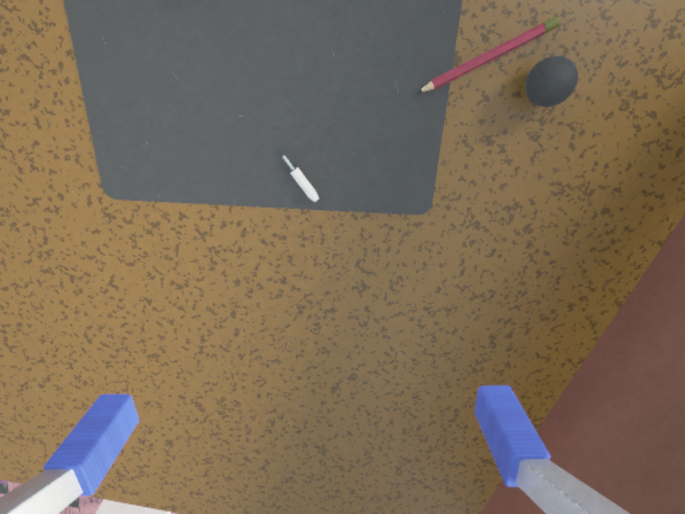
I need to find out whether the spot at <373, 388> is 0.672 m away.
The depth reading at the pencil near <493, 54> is 0.346 m.
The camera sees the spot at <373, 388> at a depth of 0.517 m.
